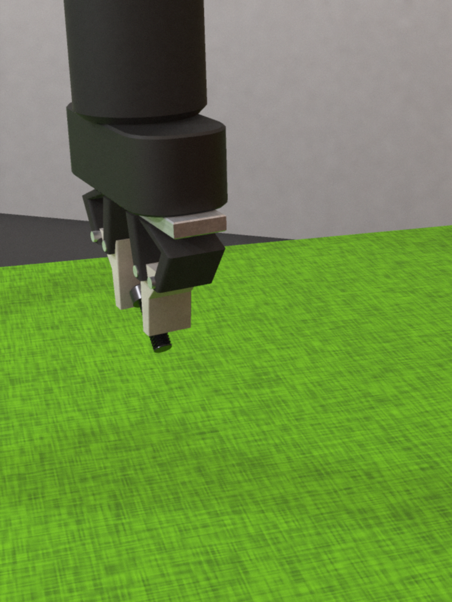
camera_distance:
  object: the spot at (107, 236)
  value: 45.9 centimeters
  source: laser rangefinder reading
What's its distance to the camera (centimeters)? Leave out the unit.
45.9
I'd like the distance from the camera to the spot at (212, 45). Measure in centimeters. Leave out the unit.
435.5
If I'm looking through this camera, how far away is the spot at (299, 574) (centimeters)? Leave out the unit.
58.6
